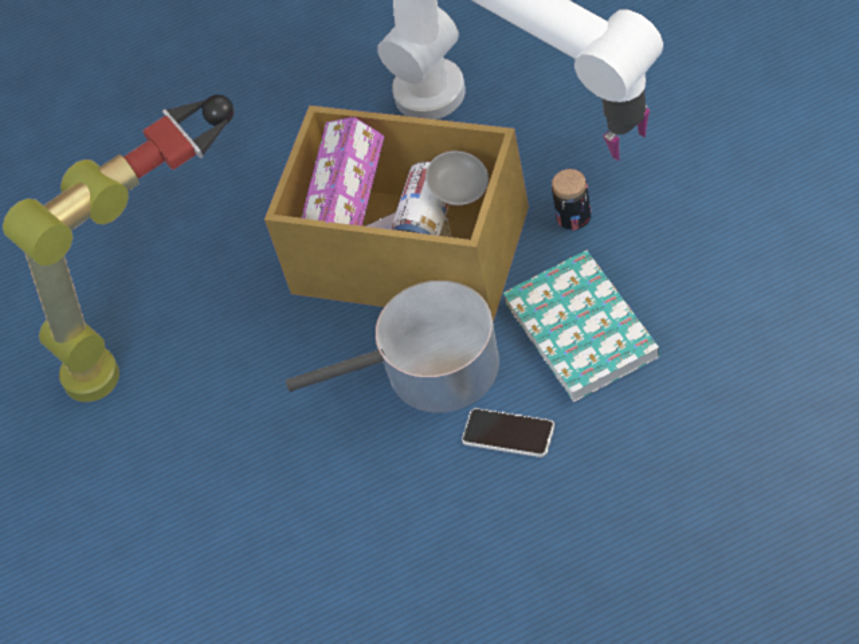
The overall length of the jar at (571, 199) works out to 0.11 meters.
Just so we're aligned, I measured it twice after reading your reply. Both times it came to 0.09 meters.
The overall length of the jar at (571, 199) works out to 0.09 meters.
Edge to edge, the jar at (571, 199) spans 0.05 meters.
